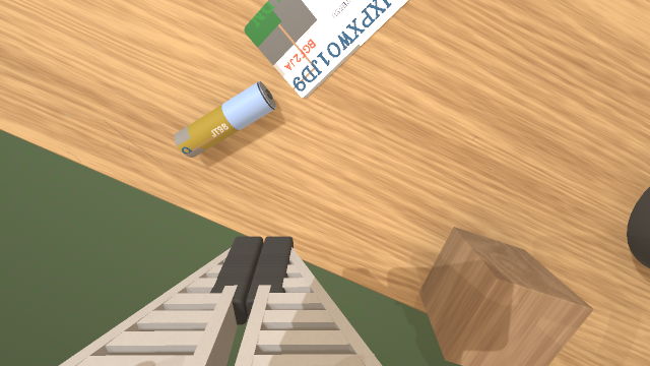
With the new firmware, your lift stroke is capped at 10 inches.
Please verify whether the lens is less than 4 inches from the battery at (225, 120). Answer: No.
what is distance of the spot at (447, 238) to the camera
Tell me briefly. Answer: 8 inches, roughly.
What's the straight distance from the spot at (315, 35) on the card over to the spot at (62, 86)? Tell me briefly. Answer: Around 7 inches.
